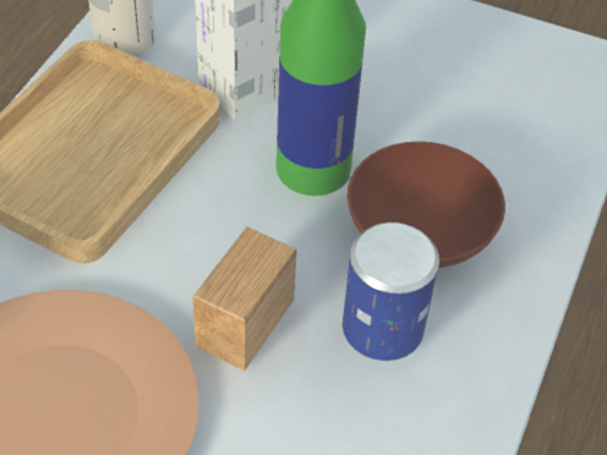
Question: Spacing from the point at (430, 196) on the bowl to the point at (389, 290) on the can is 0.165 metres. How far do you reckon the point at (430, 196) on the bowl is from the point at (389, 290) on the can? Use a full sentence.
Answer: A straight line from the point at (430, 196) on the bowl to the point at (389, 290) on the can would be 0.165 metres long.

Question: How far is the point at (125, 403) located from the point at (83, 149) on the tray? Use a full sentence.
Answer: Between the point at (83, 149) on the tray and the point at (125, 403), the distance is 0.222 metres.

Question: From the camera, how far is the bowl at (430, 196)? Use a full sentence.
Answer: Seen from the camera, the bowl at (430, 196) lies at a depth of 0.83 metres.

